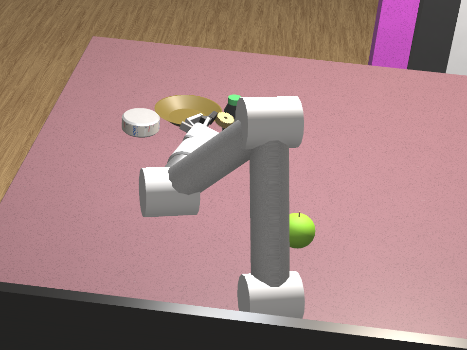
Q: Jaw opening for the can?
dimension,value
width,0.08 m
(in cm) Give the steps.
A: Real span = 8.0 cm (as stated)
There's nothing to calculate: the width is 8.0 cm.
